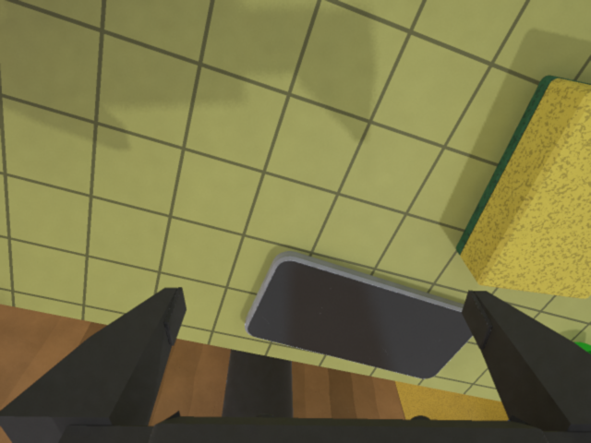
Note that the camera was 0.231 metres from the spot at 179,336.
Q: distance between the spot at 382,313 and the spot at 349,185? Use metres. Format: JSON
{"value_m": 0.081}

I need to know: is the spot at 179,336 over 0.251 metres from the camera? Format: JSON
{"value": false}

